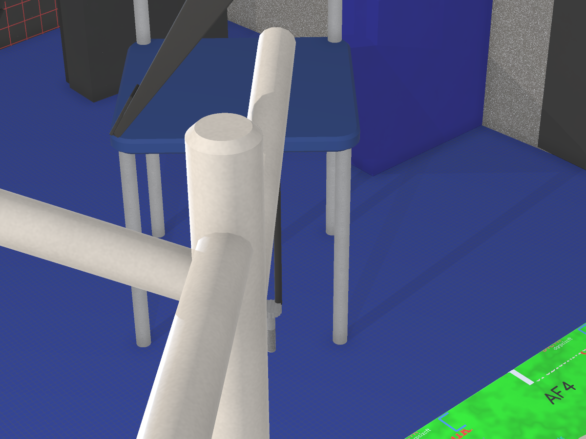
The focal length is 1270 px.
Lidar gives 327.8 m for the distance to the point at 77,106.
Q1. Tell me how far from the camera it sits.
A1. I think there's been a mix-up: it looks like 327.8 cm, not 327.8 m.

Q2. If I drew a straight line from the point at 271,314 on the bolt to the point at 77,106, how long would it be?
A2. About 294.6 cm apart.

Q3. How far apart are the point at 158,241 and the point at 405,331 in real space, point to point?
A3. Estimated: 223.7 cm.

